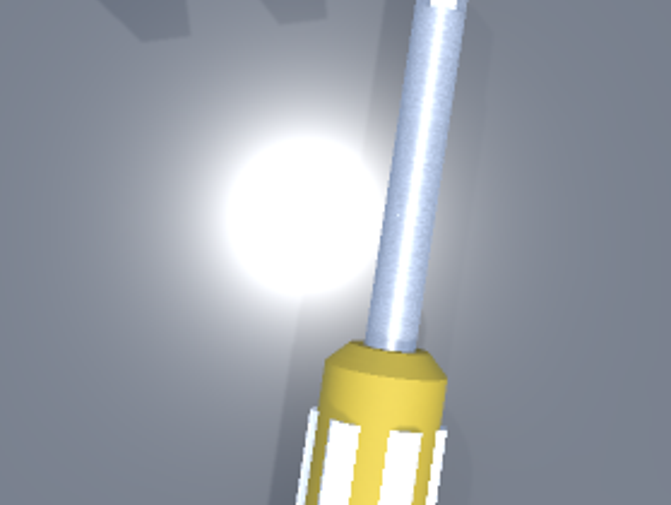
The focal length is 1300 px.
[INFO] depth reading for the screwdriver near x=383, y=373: 176 millimeters
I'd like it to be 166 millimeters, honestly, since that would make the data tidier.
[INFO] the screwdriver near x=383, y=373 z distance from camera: 176 millimeters
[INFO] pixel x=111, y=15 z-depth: 190 millimeters
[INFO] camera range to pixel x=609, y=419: 195 millimeters
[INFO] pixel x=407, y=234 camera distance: 180 millimeters
